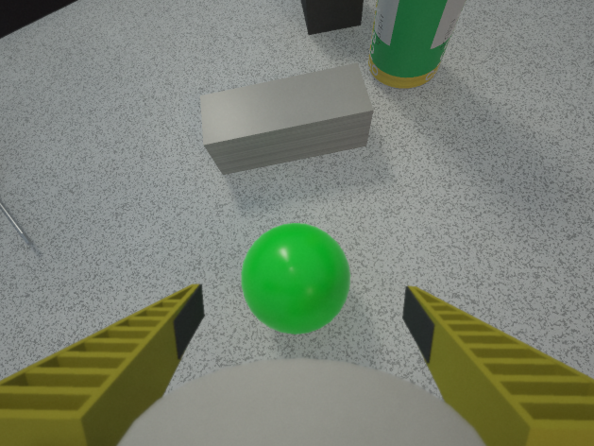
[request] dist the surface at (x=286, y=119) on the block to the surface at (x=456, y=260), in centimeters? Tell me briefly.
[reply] The distance is about 13.4 centimeters.
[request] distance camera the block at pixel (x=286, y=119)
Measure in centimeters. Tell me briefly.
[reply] Estimated at 18.5 centimeters.
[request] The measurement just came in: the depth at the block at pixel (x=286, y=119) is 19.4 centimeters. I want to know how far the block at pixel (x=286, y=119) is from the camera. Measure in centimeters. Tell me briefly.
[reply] It's 19.4 centimeters, as stated.
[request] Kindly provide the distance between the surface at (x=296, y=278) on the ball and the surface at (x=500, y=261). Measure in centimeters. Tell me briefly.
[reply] I get 13.7 centimeters.
